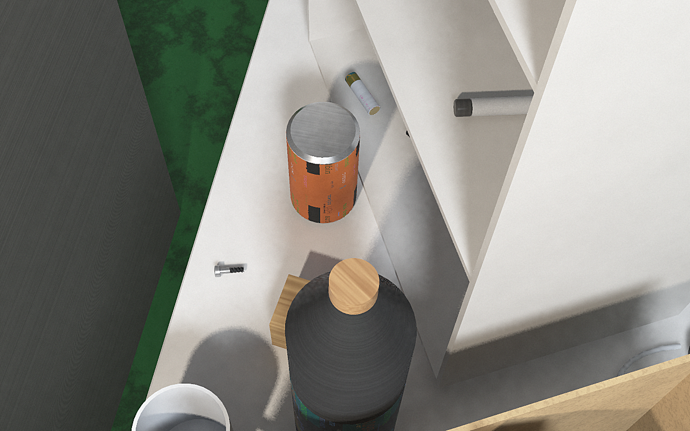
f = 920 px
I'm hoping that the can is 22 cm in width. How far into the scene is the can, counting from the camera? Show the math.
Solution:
Physical size ≈ 6.3 cm
Edge pixels: (288, 162), (358, 162)
Size in the image = 358 − 288 = 70 px
Distance = focal length × physical size ÷ size in the image = 920 × 6.3 ÷ 70 = 82.8 cm
